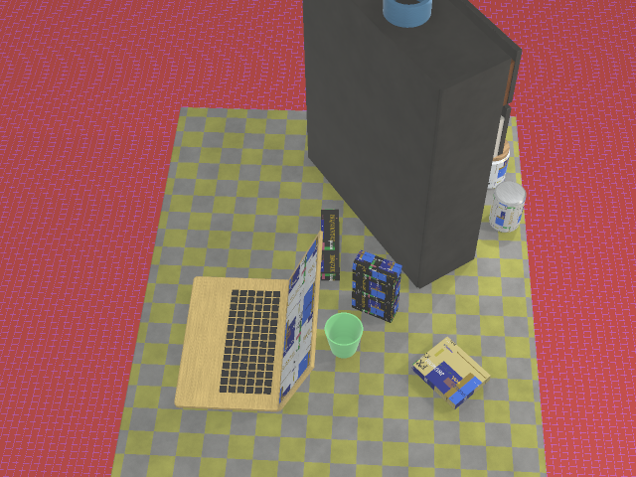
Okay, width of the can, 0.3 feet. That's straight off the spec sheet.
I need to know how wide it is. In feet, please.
0.3 feet.

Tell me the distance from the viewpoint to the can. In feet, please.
10.2 feet.

